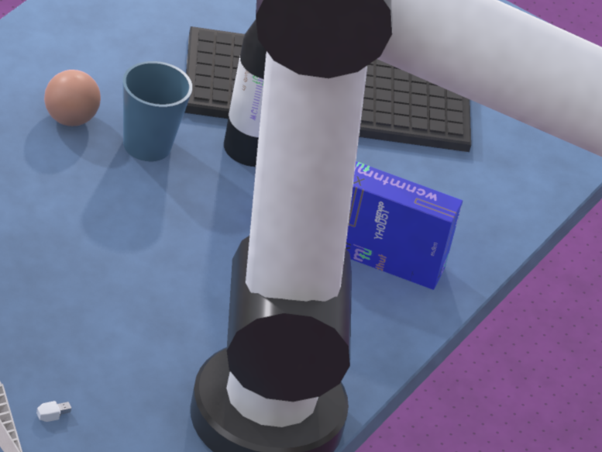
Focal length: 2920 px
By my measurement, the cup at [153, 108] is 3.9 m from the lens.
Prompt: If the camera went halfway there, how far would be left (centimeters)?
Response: 195 centimetres

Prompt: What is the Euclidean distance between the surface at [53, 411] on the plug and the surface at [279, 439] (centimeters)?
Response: Around 28 centimetres

